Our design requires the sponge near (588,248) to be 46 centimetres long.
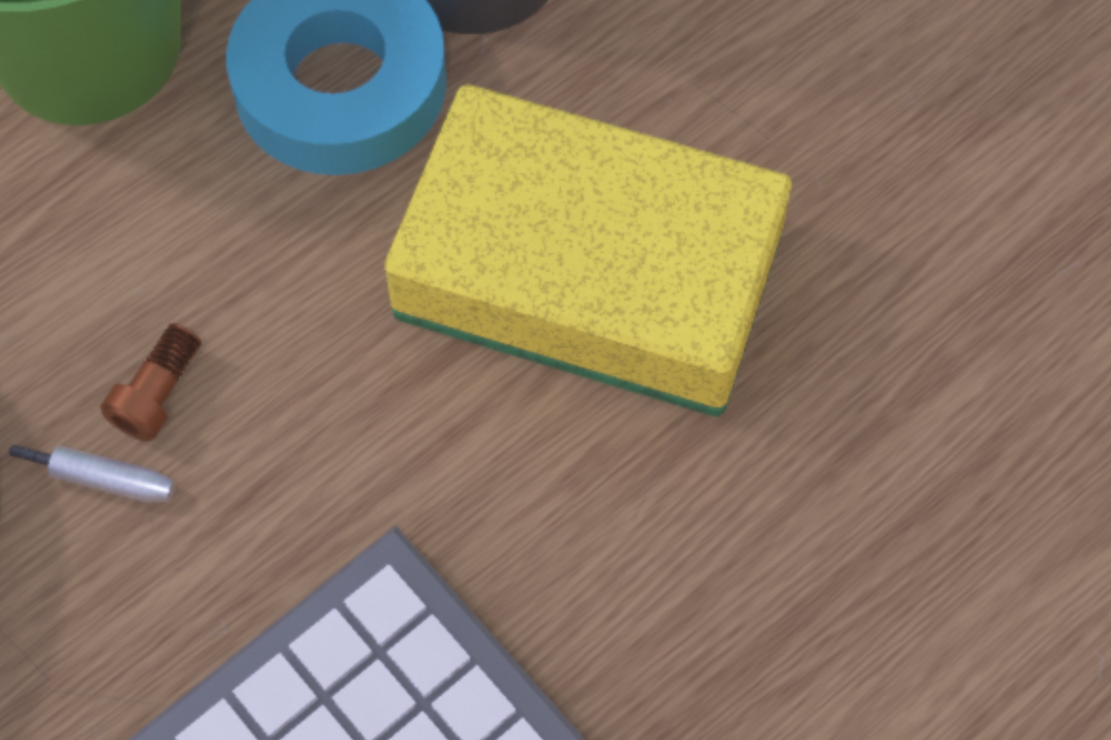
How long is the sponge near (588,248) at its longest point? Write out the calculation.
Distance ≈ 60.1 cm
Edge pixels: (416, 194), (760, 298)
Size in the image = √((760 − 416)² + (298 − 194)²) = 359 px
Focal length ≈ 2050 px
Actual size = distance × size in the image ÷ focal length = 60.1 × 359 ÷ 2050 = 10.5 cm
